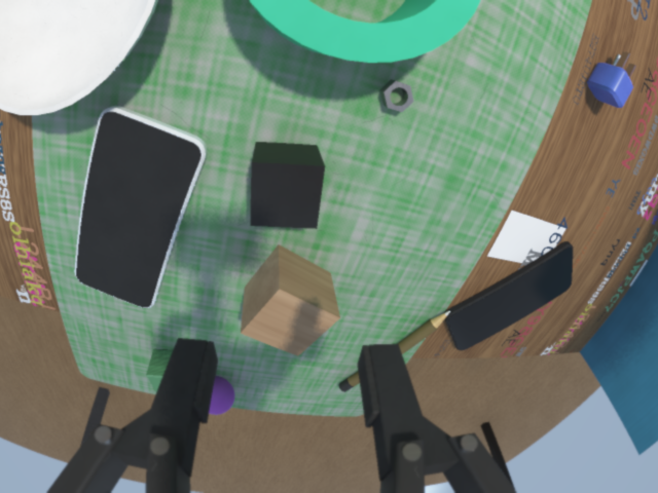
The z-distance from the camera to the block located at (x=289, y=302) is 195 millimeters.
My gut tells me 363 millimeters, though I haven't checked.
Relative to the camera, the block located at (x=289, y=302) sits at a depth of 195 millimeters.
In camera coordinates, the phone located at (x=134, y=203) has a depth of 183 millimeters.
